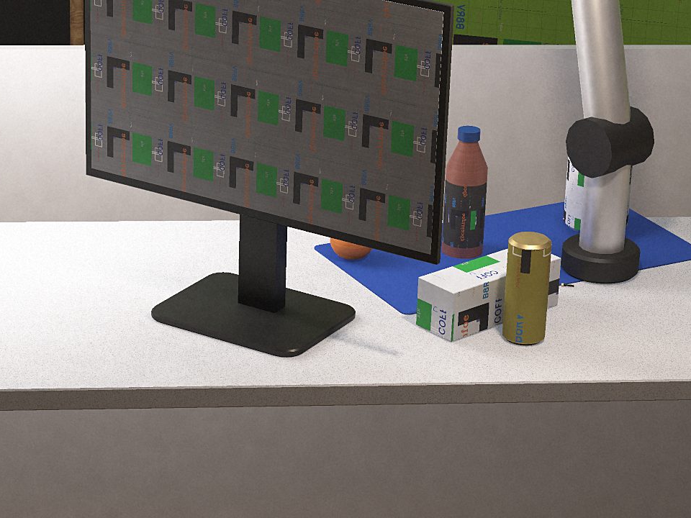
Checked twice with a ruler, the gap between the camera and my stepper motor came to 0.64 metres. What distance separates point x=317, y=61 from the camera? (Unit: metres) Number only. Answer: 2.81
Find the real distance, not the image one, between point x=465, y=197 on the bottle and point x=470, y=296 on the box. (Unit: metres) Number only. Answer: 0.25
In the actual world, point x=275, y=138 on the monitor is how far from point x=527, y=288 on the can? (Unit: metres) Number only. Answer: 0.36
